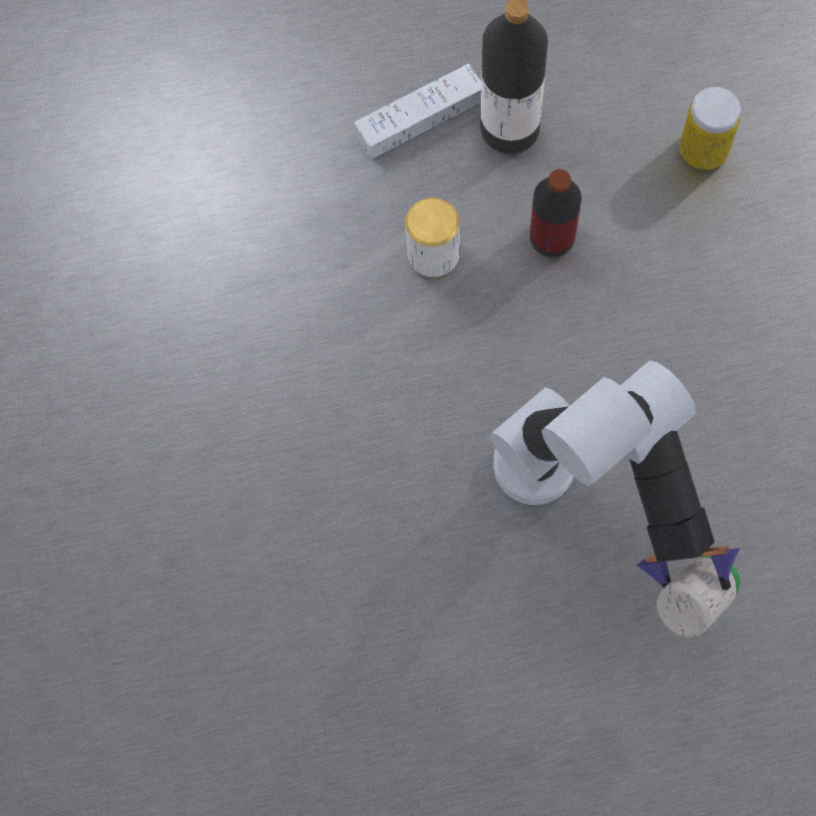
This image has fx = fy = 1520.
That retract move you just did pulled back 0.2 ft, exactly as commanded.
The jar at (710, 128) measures 0.2 ft across.
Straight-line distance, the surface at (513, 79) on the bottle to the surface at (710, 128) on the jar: 1 ft.
